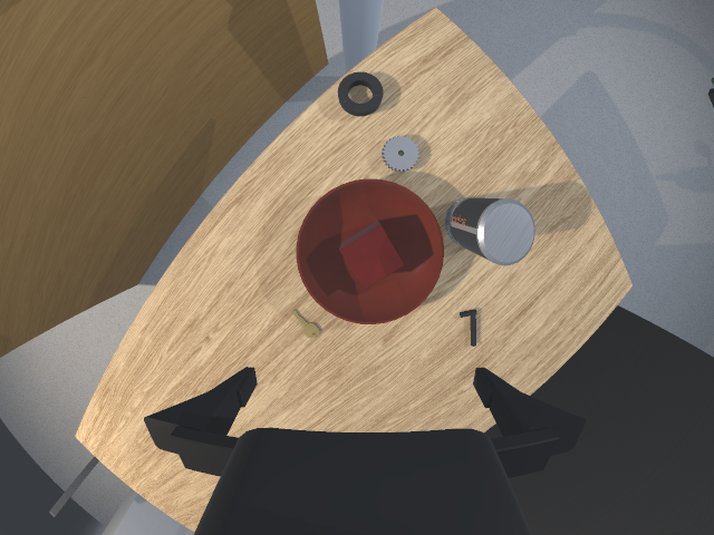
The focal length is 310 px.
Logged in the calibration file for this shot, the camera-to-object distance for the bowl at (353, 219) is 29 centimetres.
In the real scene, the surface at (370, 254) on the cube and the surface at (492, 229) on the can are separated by 10.1 centimetres, point to point.
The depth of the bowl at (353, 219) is 29 centimetres.
